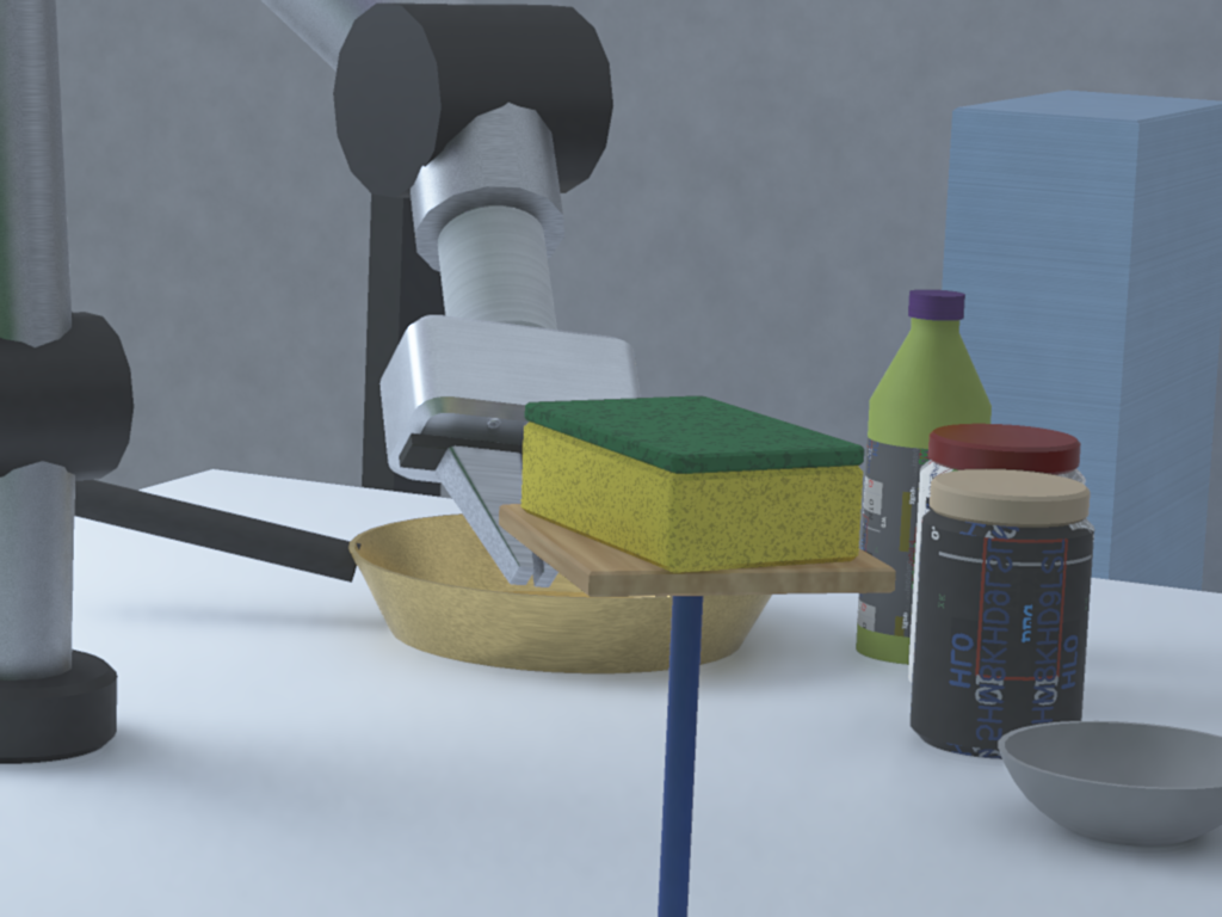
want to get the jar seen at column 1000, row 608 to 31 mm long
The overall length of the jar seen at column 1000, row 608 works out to 141 mm.
